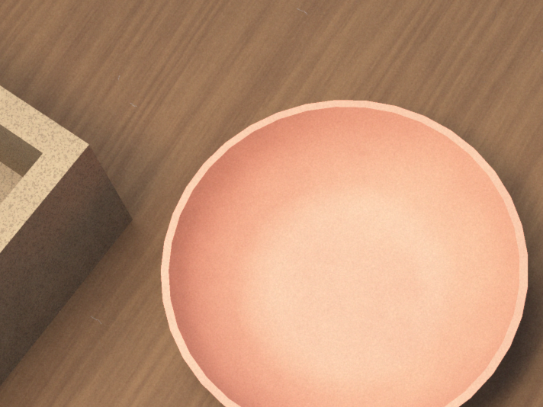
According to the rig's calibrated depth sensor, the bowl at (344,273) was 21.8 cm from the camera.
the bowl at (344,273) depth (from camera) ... 21.8 cm
